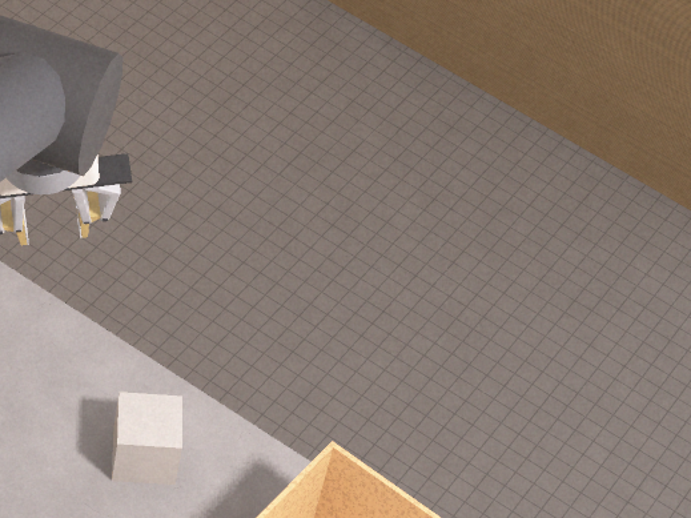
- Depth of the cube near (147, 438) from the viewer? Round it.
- I'd say 2 m.
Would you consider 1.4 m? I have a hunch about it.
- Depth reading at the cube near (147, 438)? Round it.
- I'd estimate 2 m.
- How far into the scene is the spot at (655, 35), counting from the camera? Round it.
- About 3.4 m from the camera.
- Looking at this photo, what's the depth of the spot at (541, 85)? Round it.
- It's roughly 3.6 m from the lens.
